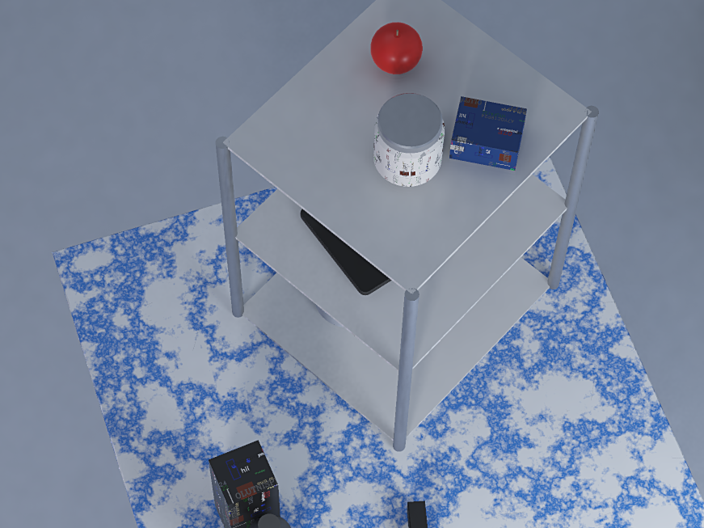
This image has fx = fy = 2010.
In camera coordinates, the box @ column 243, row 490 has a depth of 268 centimetres.
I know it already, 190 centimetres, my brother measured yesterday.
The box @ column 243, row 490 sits 190 centimetres from the camera.
